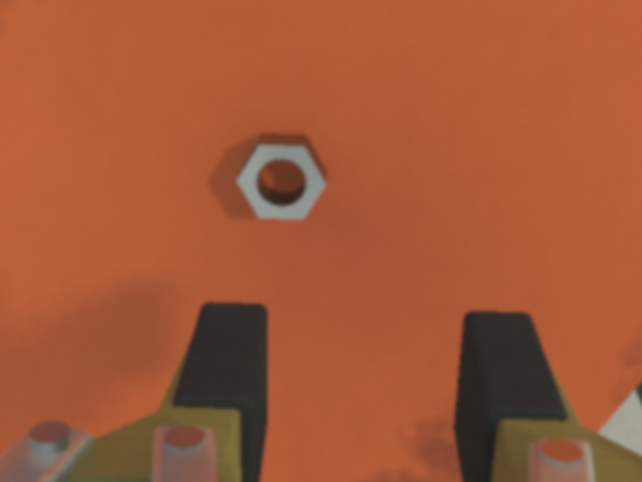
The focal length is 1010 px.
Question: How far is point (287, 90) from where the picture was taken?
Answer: roughly 21 cm

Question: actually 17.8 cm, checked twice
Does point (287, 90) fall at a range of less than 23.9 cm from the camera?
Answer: yes

